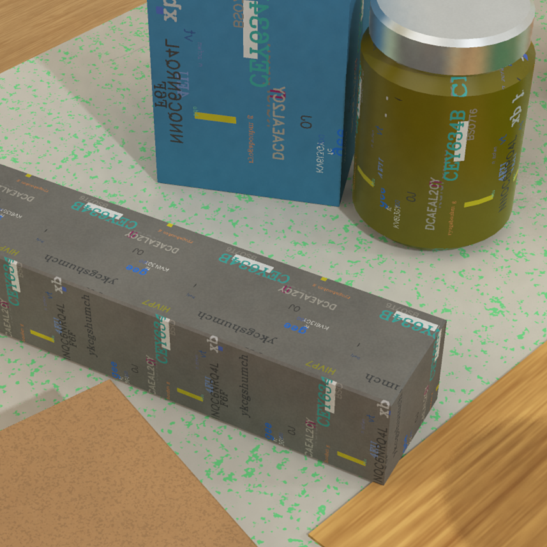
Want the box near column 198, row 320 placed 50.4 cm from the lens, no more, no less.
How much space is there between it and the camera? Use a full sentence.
The depth at the box near column 198, row 320 is 44.6 cm.
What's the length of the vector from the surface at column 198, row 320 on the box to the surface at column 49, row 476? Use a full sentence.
The direct distance between the surface at column 198, row 320 on the box and the surface at column 49, row 476 works out to 7.5 cm.
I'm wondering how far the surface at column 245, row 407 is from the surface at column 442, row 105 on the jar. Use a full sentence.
Between the surface at column 442, row 105 on the jar and the surface at column 245, row 407, the distance is 12.6 cm.
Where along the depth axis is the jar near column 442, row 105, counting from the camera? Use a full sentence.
Relative to the camera, the jar near column 442, row 105 sits at a depth of 48.4 cm.
